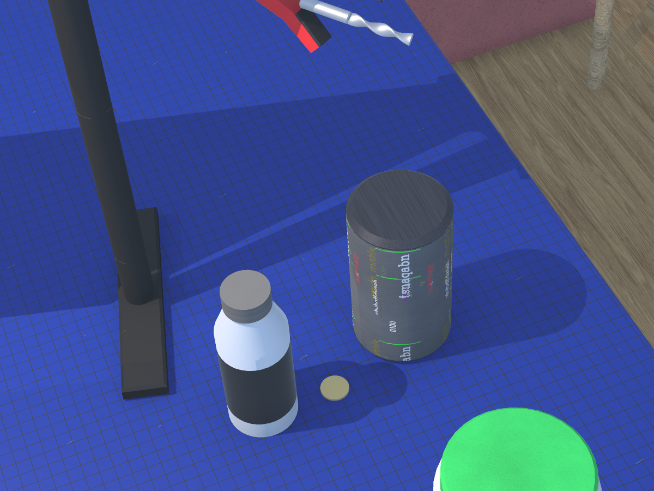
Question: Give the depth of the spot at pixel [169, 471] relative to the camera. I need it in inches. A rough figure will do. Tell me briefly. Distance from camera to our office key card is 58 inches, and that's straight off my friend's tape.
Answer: The depth of the spot at pixel [169, 471] is 35 inches.

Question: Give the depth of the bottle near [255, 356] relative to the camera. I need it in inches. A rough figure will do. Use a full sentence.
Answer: Relative to the camera, the bottle near [255, 356] sits at a depth of 33 inches.

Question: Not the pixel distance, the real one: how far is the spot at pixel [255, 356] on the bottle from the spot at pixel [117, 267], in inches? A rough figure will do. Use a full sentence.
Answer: The spot at pixel [255, 356] on the bottle and the spot at pixel [117, 267] are 6 inches apart.

